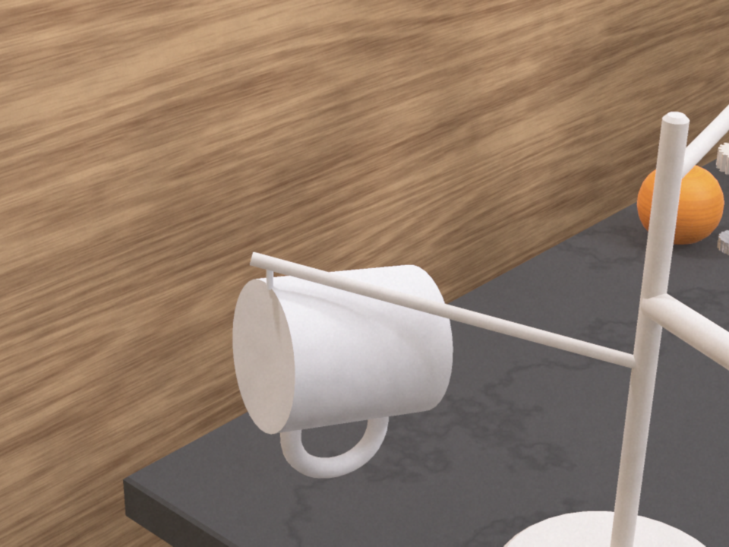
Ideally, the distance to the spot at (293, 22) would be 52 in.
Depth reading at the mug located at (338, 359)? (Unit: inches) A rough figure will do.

25 in

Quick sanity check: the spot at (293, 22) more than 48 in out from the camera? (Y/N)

N

